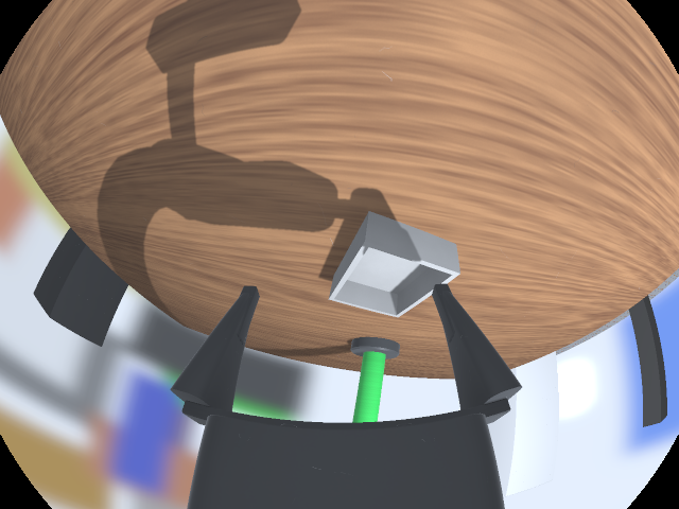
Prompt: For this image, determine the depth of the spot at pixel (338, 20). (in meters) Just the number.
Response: 0.067

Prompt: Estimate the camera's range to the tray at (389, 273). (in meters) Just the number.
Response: 0.211

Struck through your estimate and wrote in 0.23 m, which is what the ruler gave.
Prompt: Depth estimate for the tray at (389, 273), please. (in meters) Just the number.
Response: 0.23

